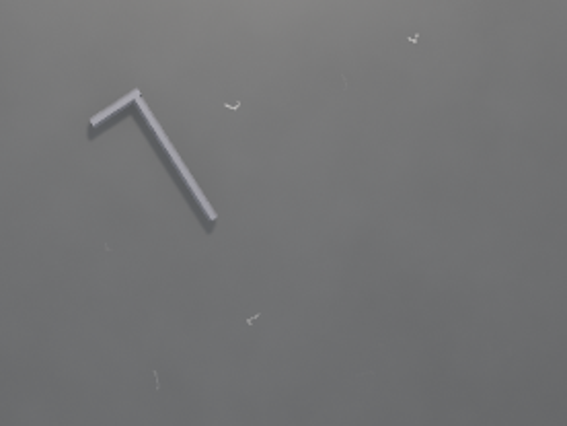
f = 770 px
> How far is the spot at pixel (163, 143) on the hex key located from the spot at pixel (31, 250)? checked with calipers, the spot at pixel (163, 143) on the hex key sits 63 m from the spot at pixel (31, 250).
That 63 m doesn't fit this picture. I'd estimate 63 mm.
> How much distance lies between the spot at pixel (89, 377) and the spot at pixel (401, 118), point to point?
155 mm
